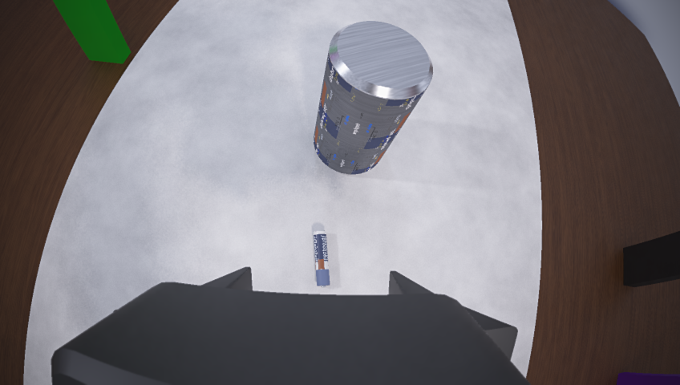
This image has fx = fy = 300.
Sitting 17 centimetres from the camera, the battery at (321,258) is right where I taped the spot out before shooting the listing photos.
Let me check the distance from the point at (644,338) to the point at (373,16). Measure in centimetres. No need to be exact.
161 centimetres
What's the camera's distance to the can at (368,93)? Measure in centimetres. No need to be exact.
12 centimetres
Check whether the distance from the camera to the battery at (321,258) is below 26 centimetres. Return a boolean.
true
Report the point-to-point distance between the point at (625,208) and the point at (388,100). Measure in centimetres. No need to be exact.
148 centimetres
